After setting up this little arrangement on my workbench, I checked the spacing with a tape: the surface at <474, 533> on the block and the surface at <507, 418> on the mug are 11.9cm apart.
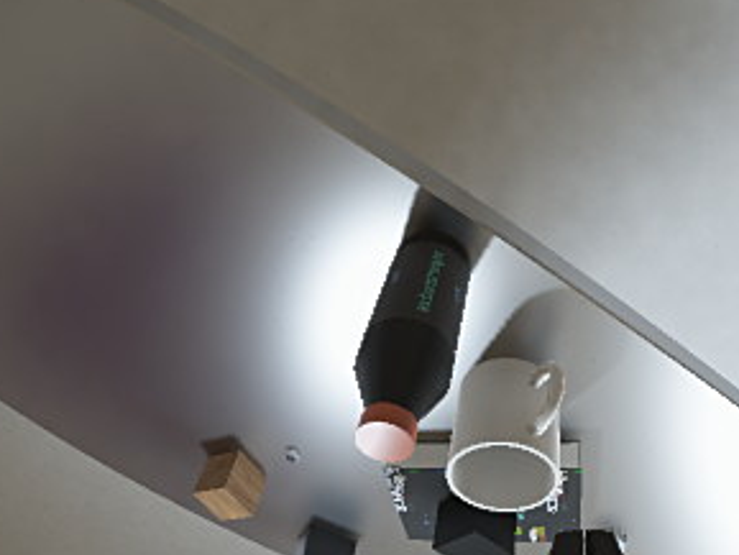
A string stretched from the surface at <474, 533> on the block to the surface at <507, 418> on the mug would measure 11.9cm.
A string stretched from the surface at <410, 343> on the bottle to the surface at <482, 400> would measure 12.9cm.
